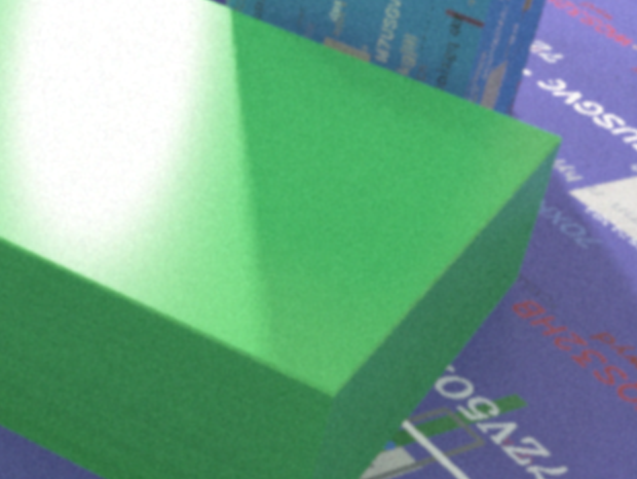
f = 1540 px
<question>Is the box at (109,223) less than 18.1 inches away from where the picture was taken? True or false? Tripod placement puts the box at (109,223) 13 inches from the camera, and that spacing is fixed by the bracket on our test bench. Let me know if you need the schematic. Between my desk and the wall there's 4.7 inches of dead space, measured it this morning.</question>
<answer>True.</answer>
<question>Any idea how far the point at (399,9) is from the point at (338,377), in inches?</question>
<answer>Roughly 6.3 inches.</answer>
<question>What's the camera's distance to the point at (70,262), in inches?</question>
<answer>Roughly 12.4 inches.</answer>
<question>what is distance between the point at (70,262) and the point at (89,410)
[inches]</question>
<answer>Roughly 1.3 inches.</answer>
